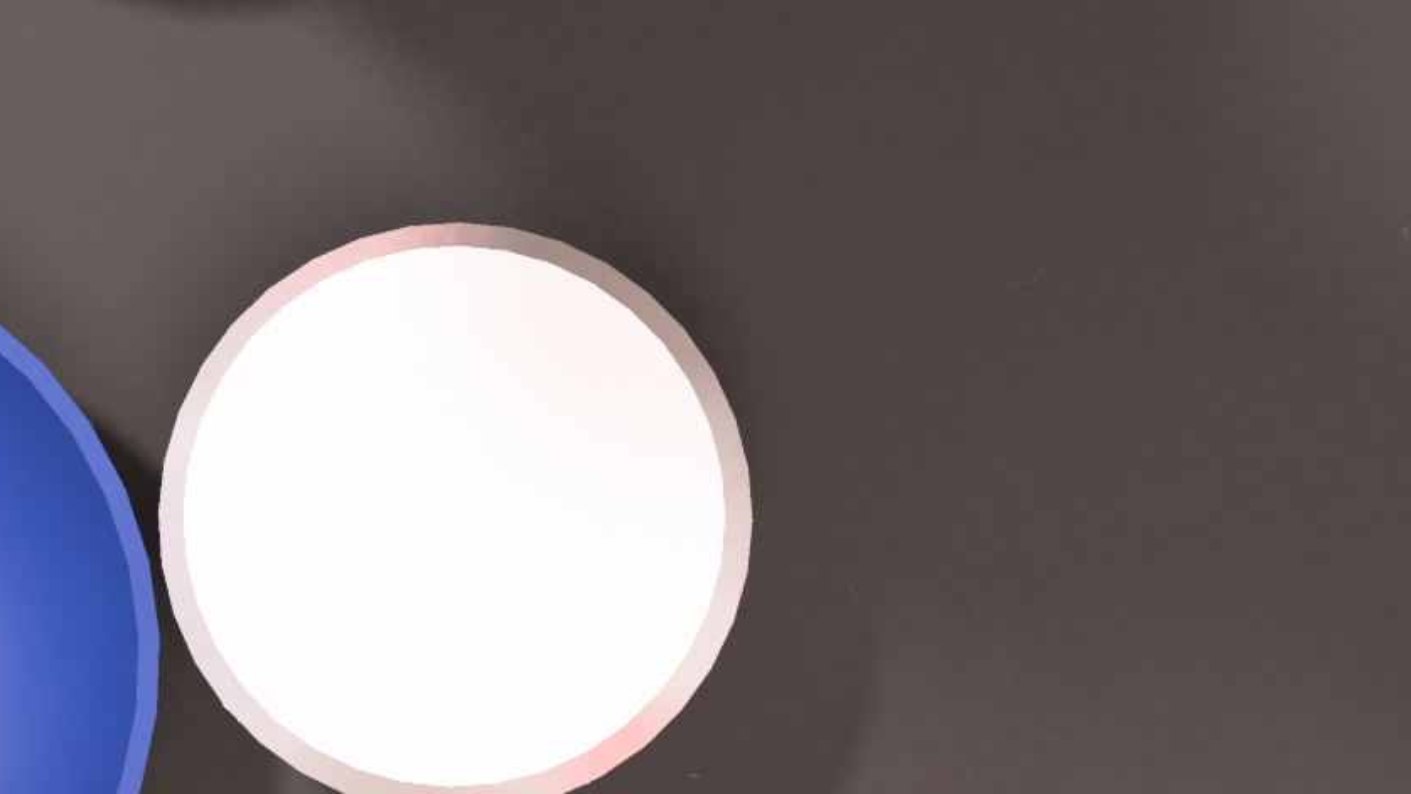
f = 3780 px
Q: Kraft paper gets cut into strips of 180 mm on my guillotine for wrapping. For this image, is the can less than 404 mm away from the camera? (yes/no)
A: No.
